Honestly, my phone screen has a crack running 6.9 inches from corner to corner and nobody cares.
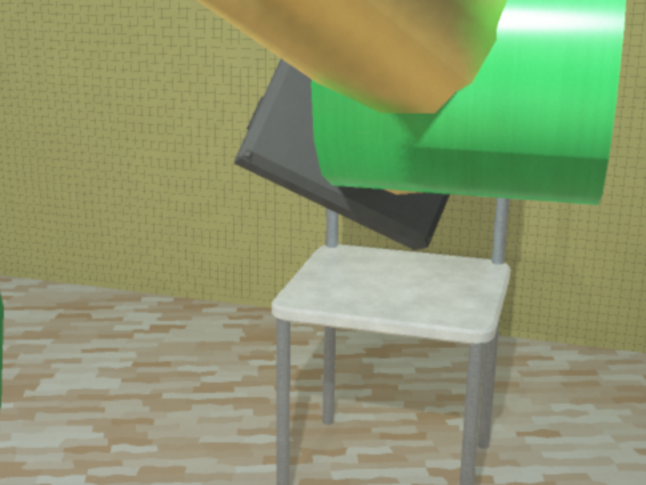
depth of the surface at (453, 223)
about 113.3 inches

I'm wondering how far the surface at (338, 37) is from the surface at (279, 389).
about 68.6 inches

